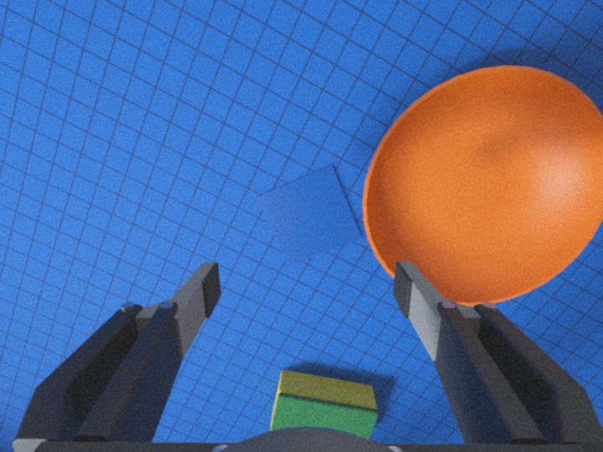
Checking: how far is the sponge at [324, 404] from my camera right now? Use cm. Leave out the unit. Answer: 32
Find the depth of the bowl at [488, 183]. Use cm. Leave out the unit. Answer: 28.1
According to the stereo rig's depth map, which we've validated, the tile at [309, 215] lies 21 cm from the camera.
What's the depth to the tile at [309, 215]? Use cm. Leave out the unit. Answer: 21
